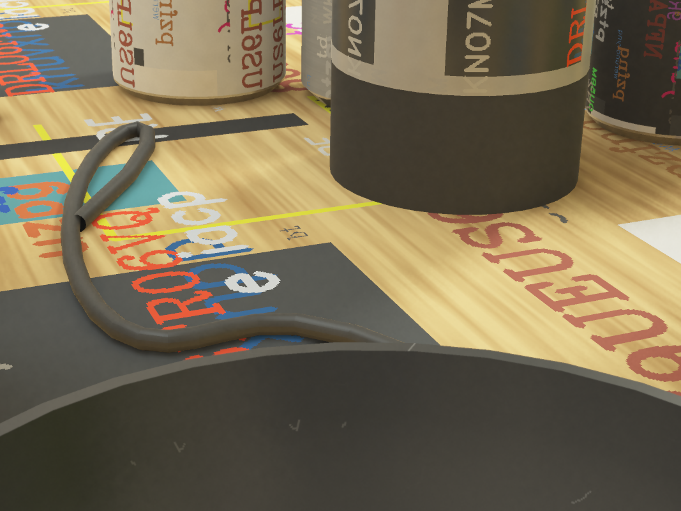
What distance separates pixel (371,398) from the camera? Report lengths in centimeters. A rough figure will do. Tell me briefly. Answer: The distance from the camera to pixel (371,398) is 22 centimeters.
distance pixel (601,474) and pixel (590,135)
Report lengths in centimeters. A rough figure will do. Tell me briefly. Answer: The direct distance between pixel (601,474) and pixel (590,135) works out to 30 centimeters.
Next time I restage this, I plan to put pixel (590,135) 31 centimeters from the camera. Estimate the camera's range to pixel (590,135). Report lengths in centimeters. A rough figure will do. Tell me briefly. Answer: The z-distance from the camera to pixel (590,135) is 50 centimeters.
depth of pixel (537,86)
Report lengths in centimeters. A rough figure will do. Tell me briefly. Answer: Pixel (537,86) has a depth from the camera of 40 centimeters.
